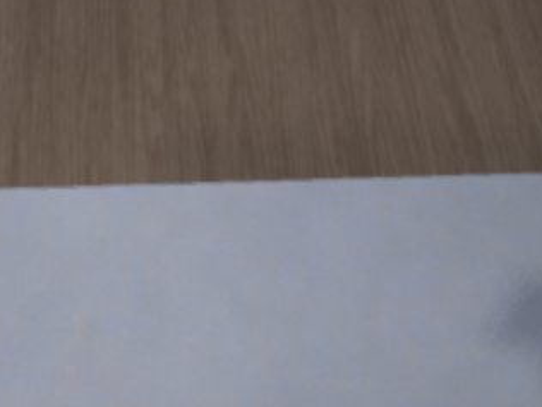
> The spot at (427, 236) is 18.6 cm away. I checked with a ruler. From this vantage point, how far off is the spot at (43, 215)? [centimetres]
16.5 cm
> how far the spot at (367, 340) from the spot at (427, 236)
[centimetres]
3.6 cm
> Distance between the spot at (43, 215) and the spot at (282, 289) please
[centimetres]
6.7 cm
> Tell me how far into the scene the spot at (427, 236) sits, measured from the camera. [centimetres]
18.6 cm
